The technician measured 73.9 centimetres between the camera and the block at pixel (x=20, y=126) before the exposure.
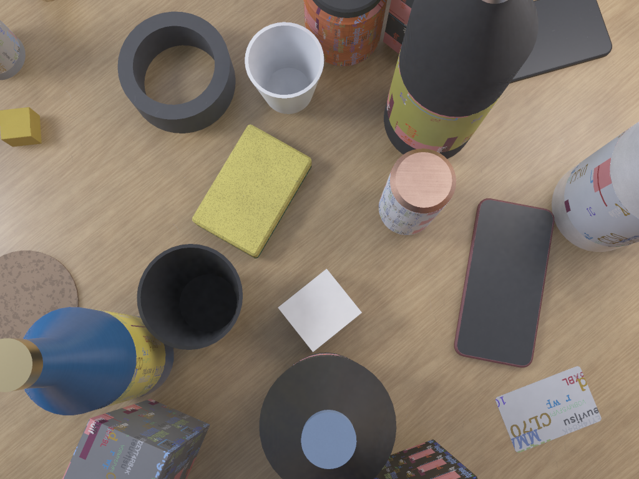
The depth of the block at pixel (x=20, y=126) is 73.9 centimetres.
